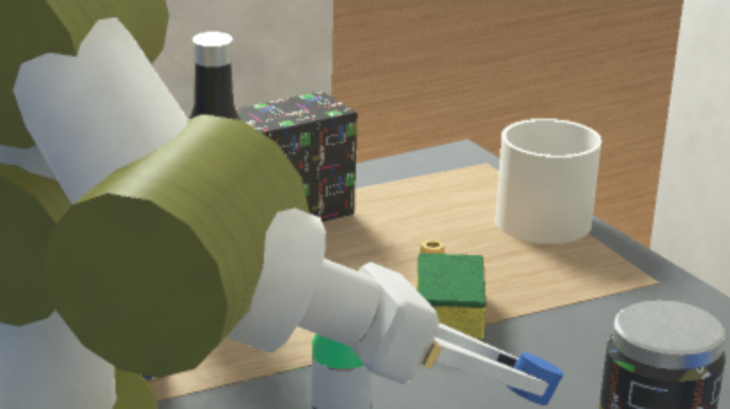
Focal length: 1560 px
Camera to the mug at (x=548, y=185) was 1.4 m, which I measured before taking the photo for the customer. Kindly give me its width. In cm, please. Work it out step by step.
Distance from the camera = 140.0 cm (your figure)
Endpoints: (498, 177), (595, 185)
Apparent size = √((595 − 498)² + (185 − 177)²) = 97 px
True size = distance from the camera × apparent size ÷ focal length = 140.0 × 97 ÷ 1560 = 8.7 cm
